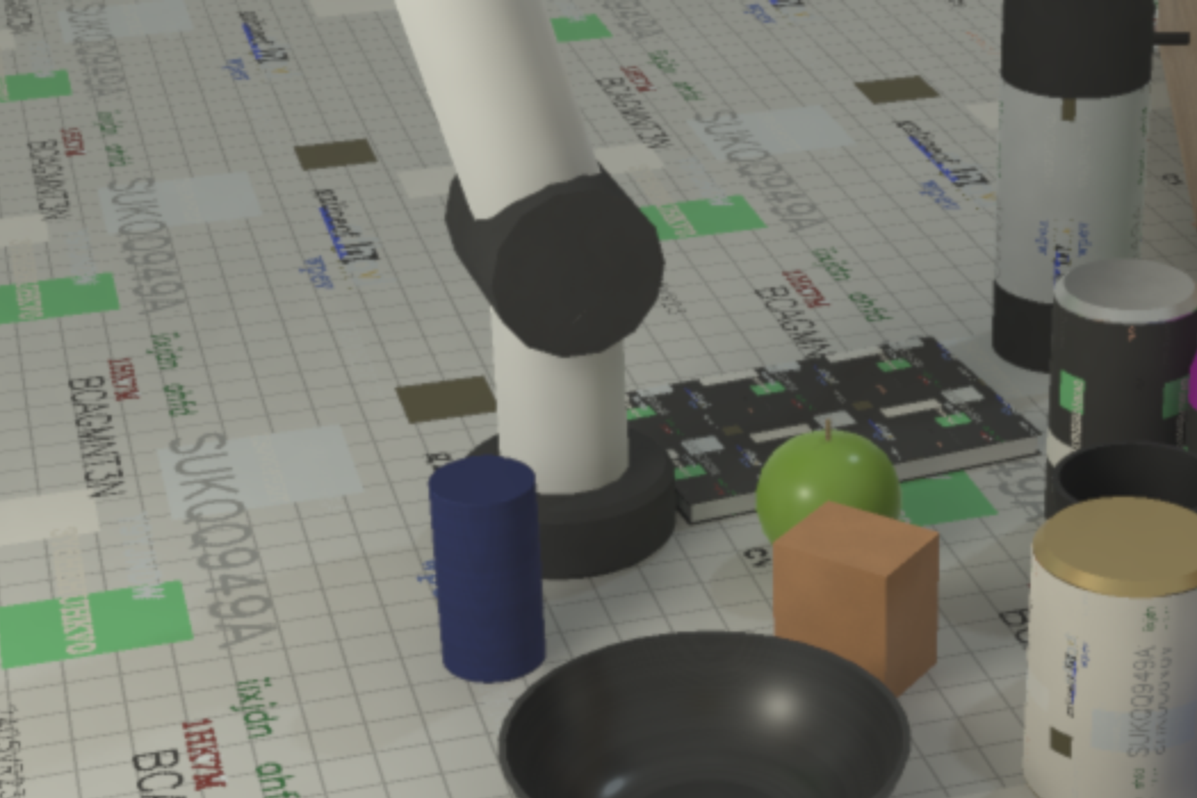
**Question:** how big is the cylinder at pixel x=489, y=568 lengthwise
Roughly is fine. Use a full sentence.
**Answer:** Along its longest axis, the cylinder at pixel x=489, y=568 measures 4 in.

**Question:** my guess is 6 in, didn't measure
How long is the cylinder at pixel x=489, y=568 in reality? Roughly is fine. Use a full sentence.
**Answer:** The longest visible dimension of the cylinder at pixel x=489, y=568 is 4 in.

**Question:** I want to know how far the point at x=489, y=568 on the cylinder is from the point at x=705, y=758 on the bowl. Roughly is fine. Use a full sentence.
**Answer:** The vector from the point at x=489, y=568 on the cylinder to the point at x=705, y=758 on the bowl has a length of 5 in.

